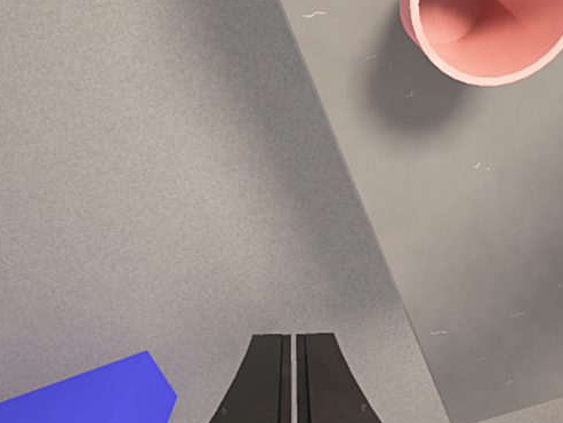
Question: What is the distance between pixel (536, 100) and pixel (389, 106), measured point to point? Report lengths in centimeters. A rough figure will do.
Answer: 9

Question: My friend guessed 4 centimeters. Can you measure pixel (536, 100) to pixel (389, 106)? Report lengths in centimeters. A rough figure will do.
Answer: 9

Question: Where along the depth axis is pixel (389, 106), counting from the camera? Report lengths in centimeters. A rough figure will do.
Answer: 28

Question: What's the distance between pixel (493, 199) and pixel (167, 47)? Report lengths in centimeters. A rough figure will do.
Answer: 91

